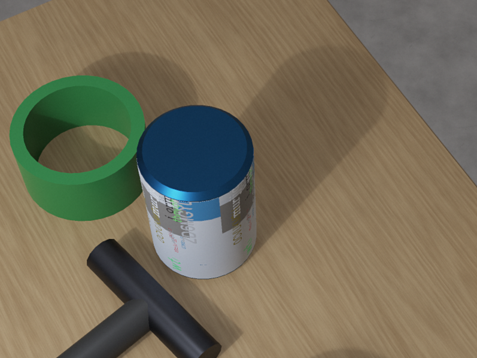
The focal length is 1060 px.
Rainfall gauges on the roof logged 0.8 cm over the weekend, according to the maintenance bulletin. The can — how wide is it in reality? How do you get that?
Distance from the camera: about 67.9 cm
Opposite edges: (145, 202), (254, 181)
Apparent span = sqrt((254 - 145)^2 + (202 - 181)^2) = 111 px
Real span = distance from the camera * apparent span / focal length = 67.9 * 111 / 1060 = 7.1 cm
